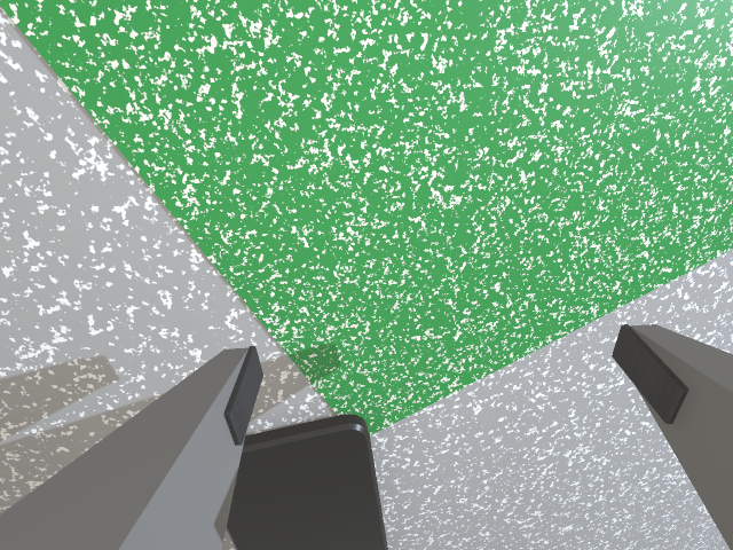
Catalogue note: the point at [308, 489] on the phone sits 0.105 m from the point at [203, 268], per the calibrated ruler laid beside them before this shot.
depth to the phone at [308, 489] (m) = 0.166
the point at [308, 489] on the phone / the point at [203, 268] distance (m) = 0.105
